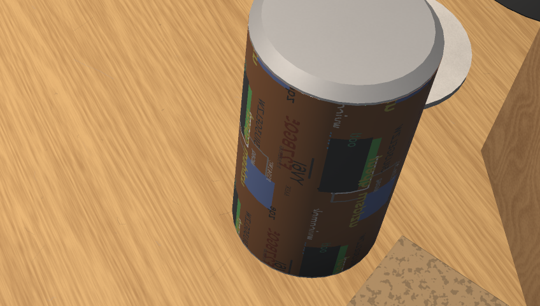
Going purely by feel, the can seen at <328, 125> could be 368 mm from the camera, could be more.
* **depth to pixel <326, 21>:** 270 mm
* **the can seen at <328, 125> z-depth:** 265 mm
